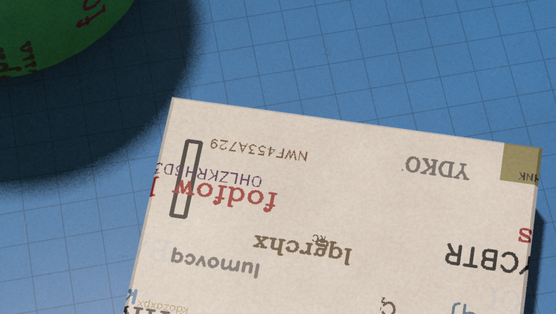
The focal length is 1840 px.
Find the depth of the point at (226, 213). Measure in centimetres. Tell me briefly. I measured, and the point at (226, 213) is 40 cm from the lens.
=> The point at (226, 213) is at a depth of 40 cm.
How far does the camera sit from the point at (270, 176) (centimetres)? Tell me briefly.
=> The distance between the lens and the point at (270, 176) is 40.4 cm.
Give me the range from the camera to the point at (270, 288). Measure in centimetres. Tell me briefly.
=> The point at (270, 288) sits 39.1 cm from the camera.
